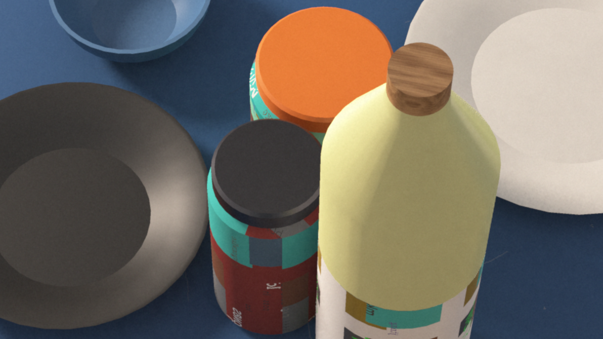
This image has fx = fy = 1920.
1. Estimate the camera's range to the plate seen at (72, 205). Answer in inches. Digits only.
46.7
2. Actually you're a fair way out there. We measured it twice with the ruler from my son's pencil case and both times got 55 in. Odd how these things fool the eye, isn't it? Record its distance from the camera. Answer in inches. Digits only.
55
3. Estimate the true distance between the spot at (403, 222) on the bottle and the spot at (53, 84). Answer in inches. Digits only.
17.2
